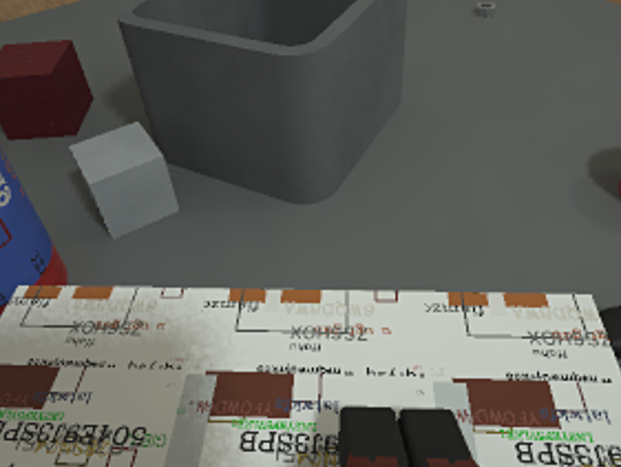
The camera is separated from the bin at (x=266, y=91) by 7.3 inches.
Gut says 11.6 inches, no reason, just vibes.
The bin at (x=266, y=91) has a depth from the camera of 7.3 inches.
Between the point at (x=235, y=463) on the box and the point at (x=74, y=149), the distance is 5.6 inches.
